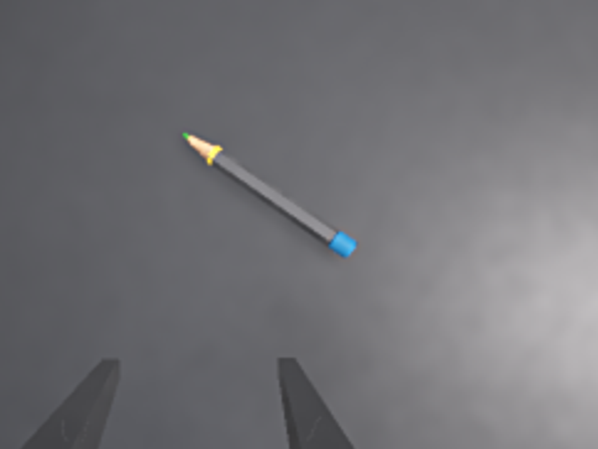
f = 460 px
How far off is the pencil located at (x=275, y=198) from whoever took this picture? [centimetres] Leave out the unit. 23.4
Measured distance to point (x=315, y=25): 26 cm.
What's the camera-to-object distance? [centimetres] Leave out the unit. 26
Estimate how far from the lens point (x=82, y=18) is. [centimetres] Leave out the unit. 27
